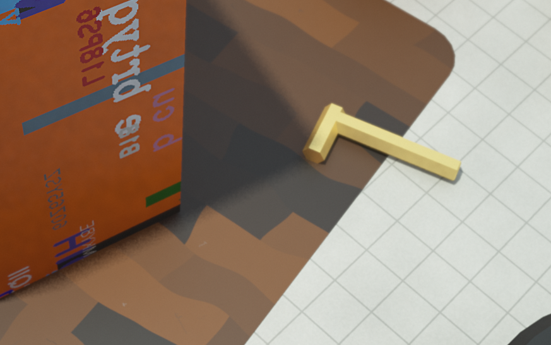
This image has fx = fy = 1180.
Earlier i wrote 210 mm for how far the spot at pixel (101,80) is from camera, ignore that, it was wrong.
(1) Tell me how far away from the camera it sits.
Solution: 286 mm.
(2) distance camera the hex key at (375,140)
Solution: 379 mm.
